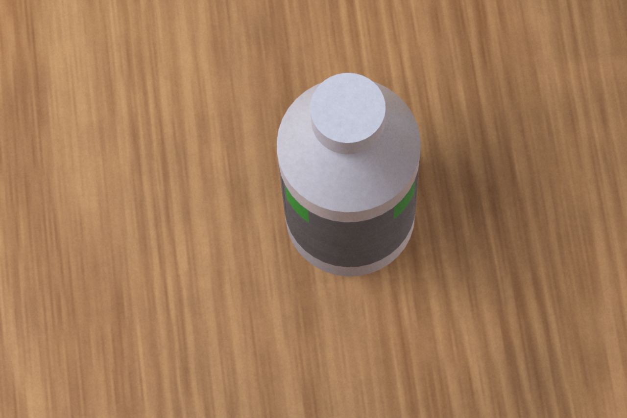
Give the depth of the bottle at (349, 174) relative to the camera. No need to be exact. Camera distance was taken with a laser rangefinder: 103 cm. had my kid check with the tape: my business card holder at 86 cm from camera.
103 cm
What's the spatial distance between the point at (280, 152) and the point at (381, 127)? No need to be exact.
7 cm
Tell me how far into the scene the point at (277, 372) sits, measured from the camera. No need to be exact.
115 cm
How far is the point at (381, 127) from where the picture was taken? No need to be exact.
101 cm
